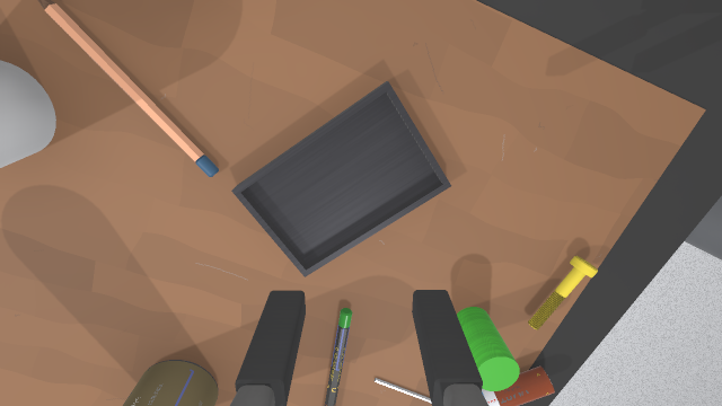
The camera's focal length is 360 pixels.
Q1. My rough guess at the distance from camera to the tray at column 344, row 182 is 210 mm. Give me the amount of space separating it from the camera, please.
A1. 206 mm

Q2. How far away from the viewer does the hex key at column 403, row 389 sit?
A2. 264 mm

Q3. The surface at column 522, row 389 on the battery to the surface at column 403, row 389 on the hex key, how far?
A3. 83 mm

